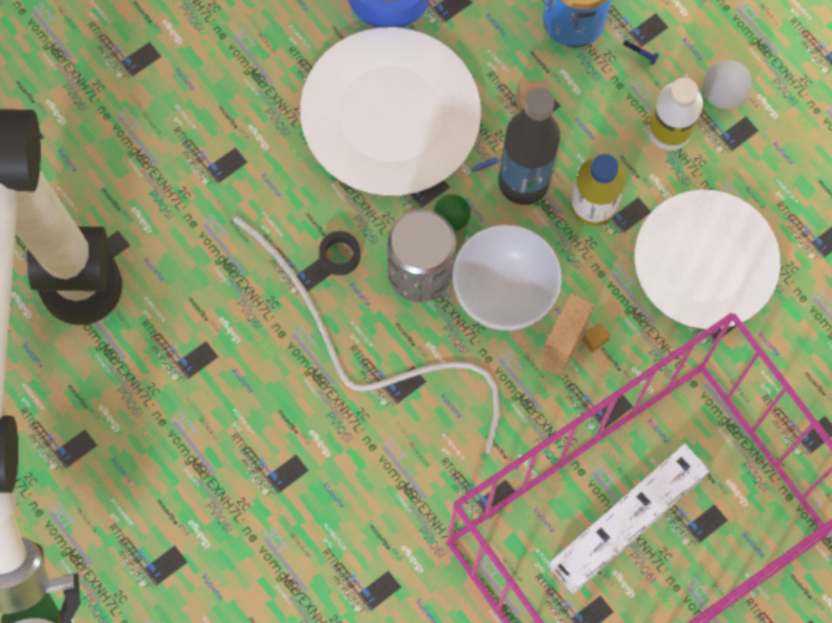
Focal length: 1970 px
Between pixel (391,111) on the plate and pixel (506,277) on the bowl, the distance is 0.8 feet.
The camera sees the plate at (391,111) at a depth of 7.5 feet.
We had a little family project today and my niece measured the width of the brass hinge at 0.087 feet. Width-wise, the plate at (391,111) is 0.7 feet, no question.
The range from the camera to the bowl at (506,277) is 7.6 feet.
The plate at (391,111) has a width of 0.7 feet.
